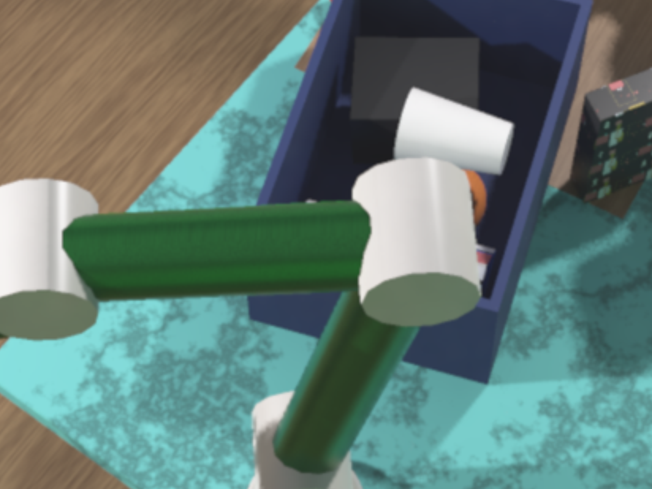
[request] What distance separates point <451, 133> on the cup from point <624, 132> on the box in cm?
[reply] 19cm
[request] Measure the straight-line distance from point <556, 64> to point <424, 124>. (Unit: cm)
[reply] 26cm
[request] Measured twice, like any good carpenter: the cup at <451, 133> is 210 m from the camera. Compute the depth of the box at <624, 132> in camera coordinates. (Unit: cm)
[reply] 213cm
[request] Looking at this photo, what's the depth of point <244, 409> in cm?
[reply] 213cm
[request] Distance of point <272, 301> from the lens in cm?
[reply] 212cm
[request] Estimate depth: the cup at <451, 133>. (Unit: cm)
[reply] 210 m can't be right. It looks like about 207cm.
